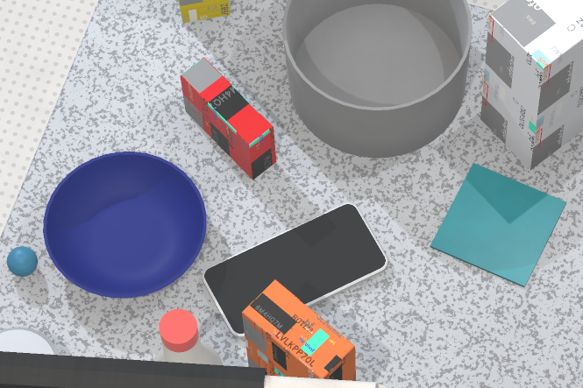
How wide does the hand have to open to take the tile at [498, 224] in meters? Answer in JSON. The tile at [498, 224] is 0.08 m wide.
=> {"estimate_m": 0.08}
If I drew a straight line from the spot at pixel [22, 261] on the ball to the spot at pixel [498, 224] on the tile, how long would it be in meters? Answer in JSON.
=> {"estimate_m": 0.37}
